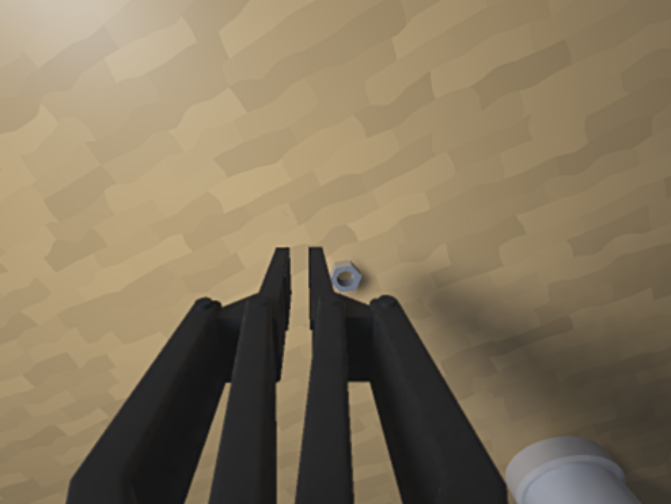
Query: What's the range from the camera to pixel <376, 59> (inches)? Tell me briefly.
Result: 7.2 in or so.
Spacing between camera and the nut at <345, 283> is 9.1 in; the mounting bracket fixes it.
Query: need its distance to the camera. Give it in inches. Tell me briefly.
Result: It's 9.1 in away.
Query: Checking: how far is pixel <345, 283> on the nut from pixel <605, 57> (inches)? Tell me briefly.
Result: I get 7.7 in.
